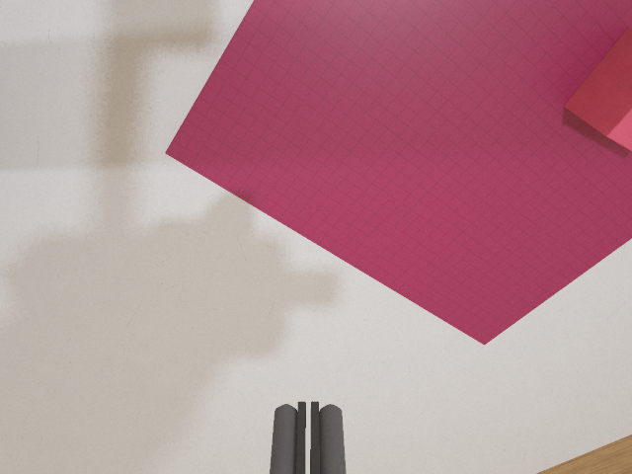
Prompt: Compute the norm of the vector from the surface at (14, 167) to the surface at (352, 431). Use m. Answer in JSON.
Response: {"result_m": 0.382}

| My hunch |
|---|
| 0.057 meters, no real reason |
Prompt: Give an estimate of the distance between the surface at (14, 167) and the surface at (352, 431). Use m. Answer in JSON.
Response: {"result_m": 0.382}

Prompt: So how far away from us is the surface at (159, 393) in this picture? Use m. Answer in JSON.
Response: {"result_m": 0.429}

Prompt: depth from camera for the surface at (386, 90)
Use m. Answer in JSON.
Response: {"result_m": 0.264}

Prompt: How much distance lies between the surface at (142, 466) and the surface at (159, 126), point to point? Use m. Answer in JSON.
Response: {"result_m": 0.41}

